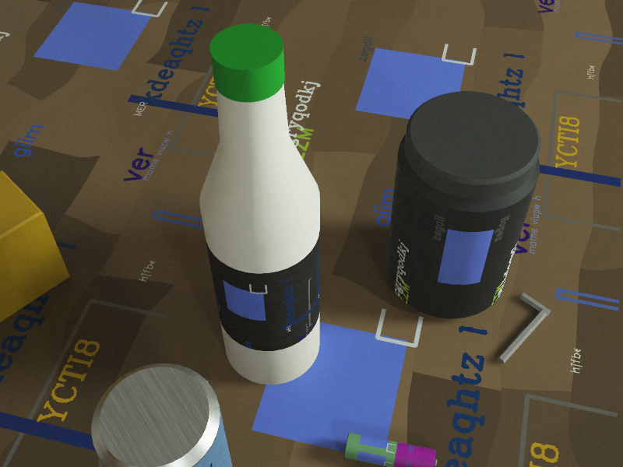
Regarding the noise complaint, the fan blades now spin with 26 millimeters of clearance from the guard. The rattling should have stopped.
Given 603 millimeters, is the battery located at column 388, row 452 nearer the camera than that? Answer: yes
